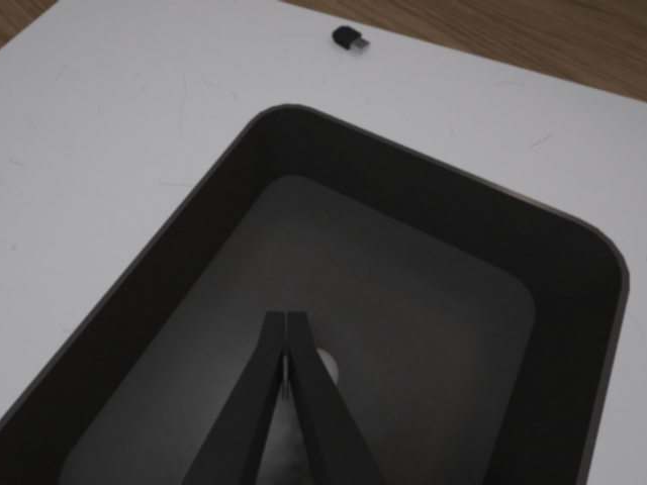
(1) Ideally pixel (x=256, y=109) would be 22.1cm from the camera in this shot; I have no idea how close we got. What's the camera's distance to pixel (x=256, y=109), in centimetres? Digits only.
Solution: 27.8
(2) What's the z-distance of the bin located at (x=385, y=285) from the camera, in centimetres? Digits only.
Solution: 21.9
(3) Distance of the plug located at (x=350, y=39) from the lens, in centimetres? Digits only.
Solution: 30.4
